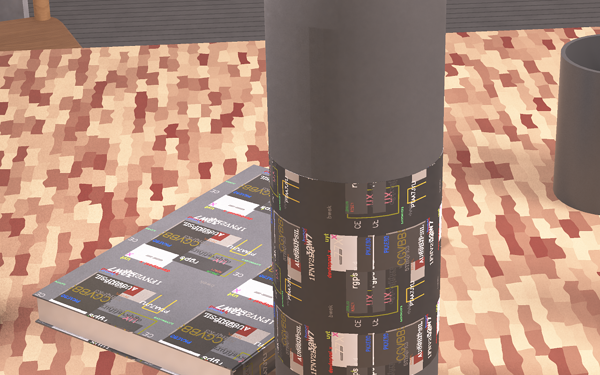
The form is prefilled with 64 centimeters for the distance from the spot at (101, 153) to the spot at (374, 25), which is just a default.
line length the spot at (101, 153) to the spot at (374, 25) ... 48.8 centimeters.
